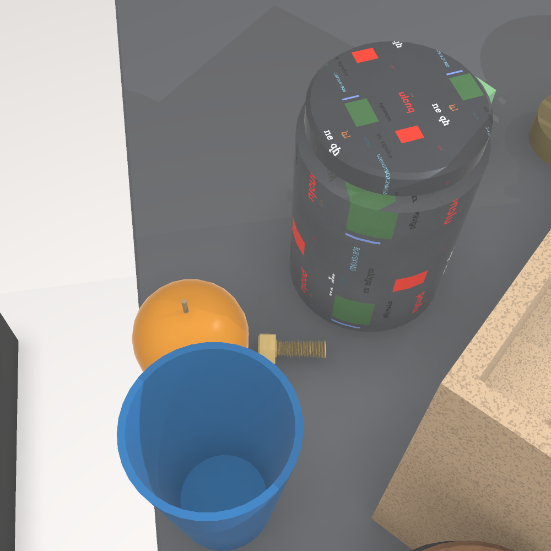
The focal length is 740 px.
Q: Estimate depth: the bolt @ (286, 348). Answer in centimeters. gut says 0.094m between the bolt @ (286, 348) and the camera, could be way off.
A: 40.2 cm
